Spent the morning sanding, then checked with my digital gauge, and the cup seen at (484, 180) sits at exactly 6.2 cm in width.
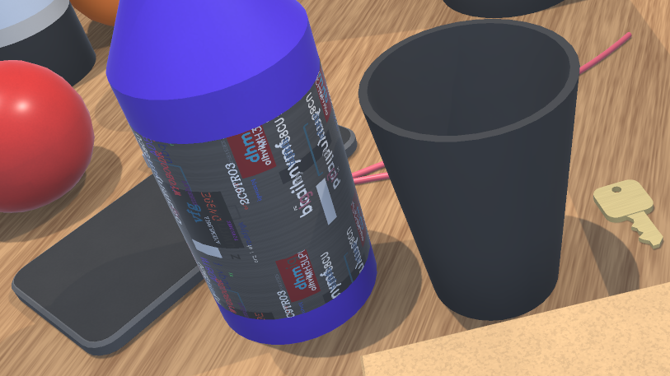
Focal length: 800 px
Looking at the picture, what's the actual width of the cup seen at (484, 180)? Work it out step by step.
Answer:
Actual span ≈ 6.2 cm (your figure)
So the width is 6.2 cm.
